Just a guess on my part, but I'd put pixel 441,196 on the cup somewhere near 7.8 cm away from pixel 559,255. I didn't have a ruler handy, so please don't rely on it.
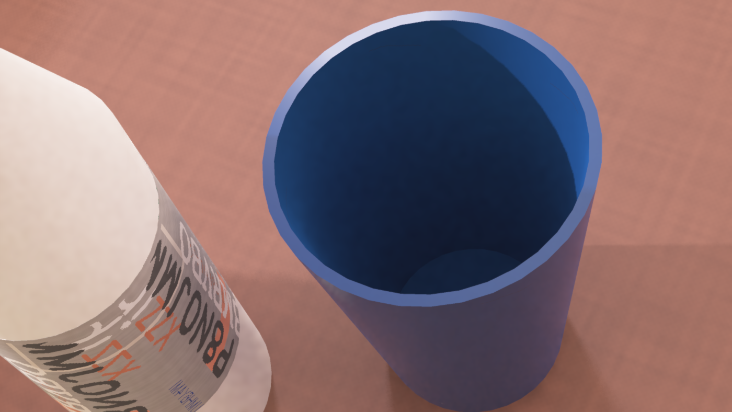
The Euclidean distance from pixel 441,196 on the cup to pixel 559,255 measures 9.9 cm.
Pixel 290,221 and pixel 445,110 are 6.7 cm apart.
